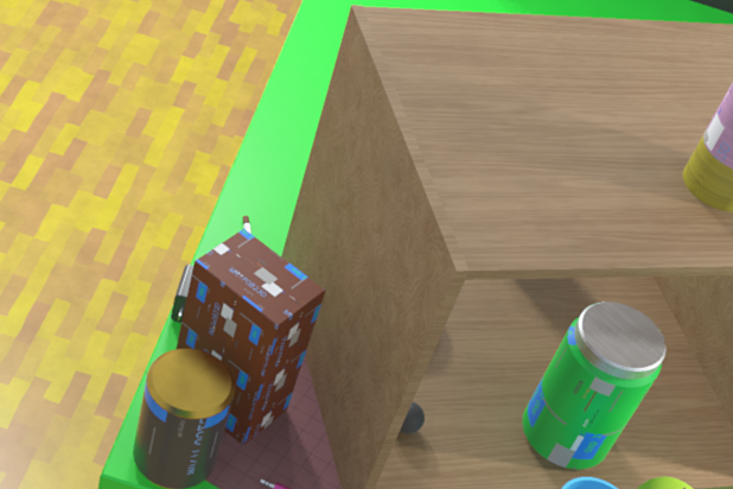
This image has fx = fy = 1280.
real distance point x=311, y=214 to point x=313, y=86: 37 cm
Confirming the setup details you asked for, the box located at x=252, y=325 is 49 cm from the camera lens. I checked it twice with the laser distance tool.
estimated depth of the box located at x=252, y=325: 49 cm
